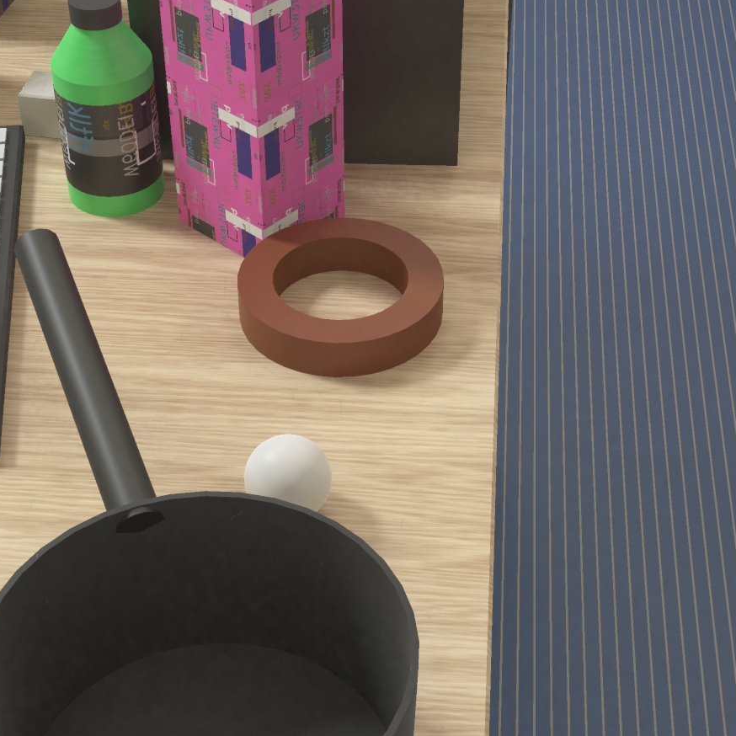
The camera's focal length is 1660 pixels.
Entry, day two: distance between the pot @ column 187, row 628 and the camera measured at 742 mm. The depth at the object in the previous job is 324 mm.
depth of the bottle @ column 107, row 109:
962 mm
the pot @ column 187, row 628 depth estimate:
742 mm
